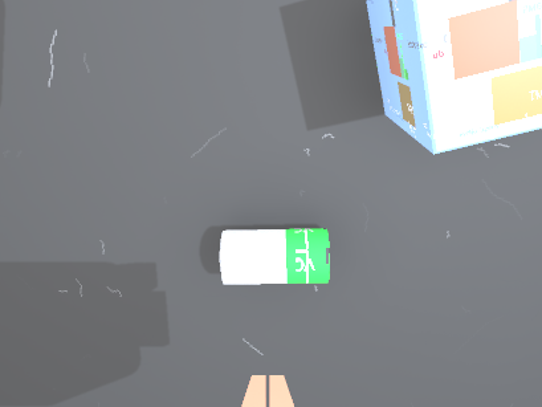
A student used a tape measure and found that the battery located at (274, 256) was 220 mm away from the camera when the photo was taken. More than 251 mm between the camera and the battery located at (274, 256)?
No
